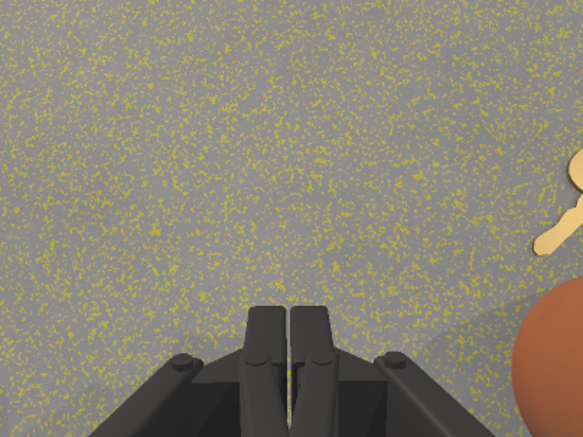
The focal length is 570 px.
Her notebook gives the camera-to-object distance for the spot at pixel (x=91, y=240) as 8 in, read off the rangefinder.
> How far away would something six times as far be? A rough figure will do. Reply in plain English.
That comes to 48 in.
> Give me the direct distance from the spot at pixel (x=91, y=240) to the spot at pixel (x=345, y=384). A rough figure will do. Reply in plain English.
It comes to 5 in.
